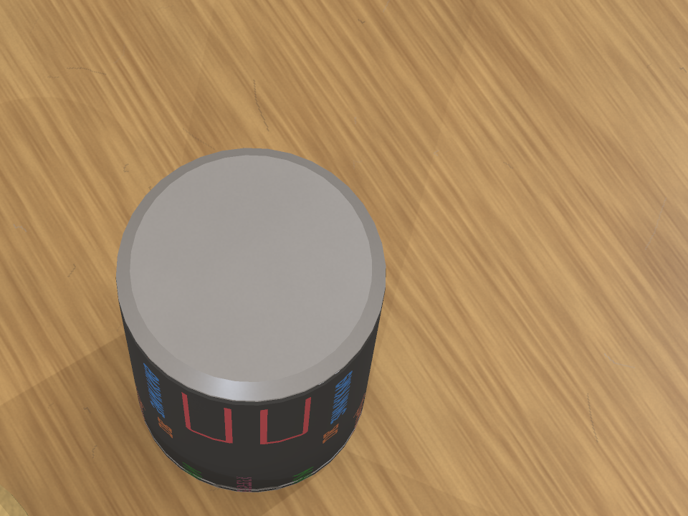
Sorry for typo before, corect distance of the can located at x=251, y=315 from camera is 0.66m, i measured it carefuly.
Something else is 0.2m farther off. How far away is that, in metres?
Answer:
0.86m
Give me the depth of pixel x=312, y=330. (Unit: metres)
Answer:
0.66m
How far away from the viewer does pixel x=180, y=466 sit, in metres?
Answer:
0.77m
